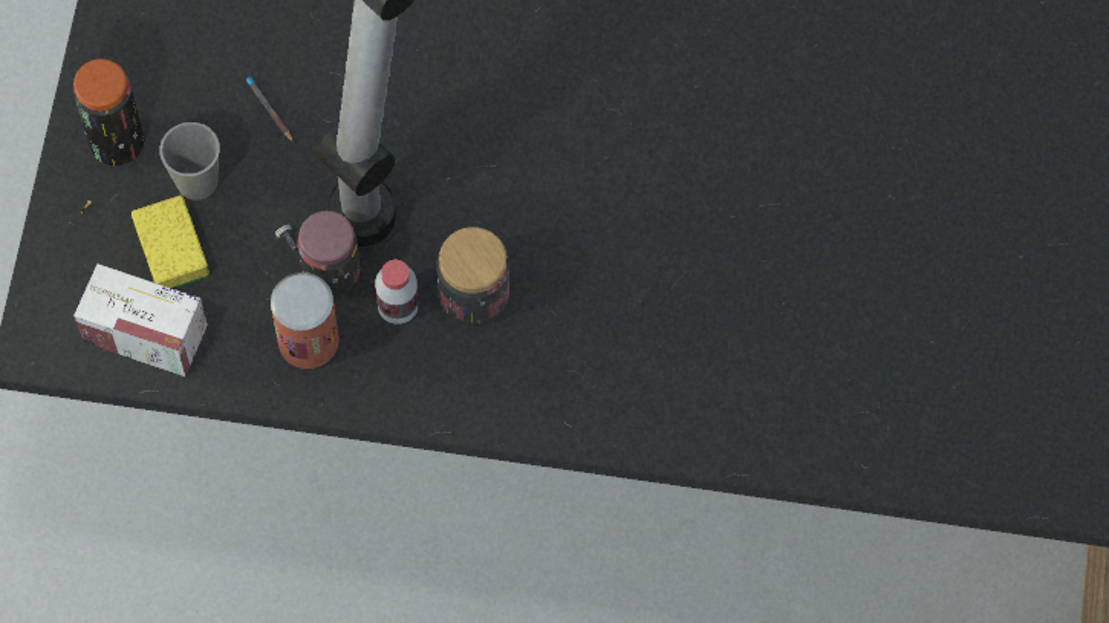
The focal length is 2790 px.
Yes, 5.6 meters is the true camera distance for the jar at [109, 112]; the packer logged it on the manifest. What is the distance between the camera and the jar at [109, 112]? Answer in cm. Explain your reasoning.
Depth ≈ 560.0 cm (as stated)
Answer: 560.0 cm
